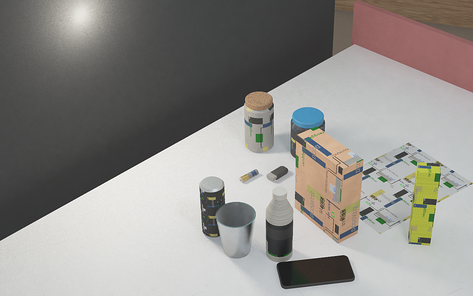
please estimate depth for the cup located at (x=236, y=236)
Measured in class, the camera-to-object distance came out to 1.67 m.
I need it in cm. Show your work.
Depth = 167.0 cm (as stated)
No estimate is needed, so the answer is 167.0 cm.
